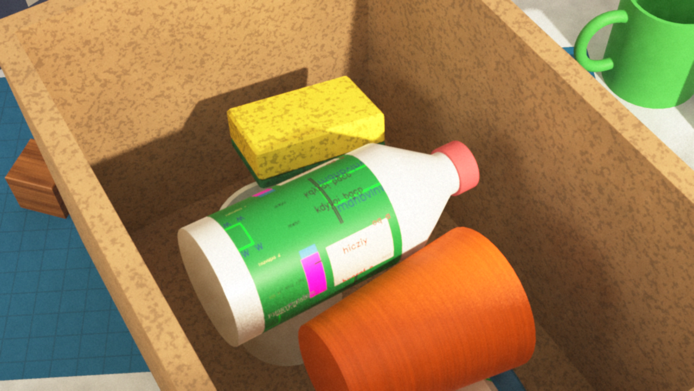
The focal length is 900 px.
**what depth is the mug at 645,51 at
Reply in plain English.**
Depth: 70.4 cm.

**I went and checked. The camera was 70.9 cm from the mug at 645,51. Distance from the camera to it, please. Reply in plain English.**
70.9 cm from the camera.

